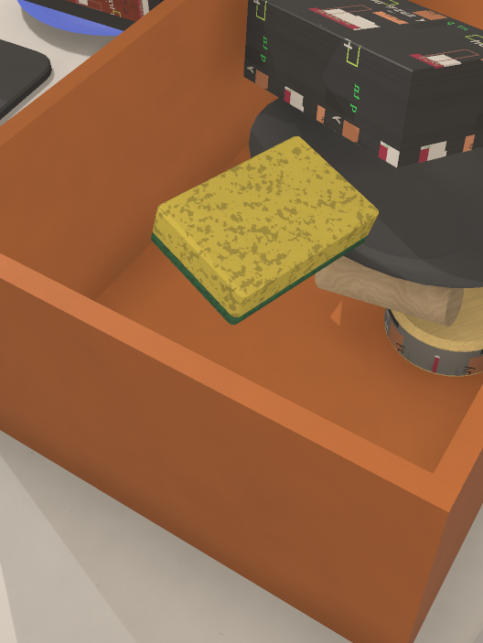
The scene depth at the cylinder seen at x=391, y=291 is 55 cm.
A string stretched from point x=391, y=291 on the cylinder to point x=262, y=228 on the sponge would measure 11 cm.
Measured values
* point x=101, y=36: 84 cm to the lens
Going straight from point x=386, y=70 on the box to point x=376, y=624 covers 30 cm.
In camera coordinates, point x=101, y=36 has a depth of 84 cm.
